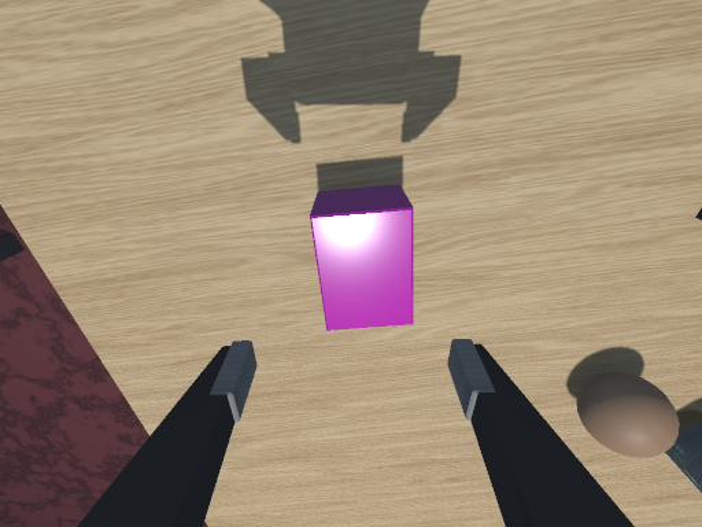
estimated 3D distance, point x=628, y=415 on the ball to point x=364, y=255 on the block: 250 millimeters.
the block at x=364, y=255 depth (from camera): 187 millimeters.
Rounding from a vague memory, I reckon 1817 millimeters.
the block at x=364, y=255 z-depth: 187 millimeters.
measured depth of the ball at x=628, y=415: 253 millimeters.
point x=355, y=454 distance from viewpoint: 356 millimeters.
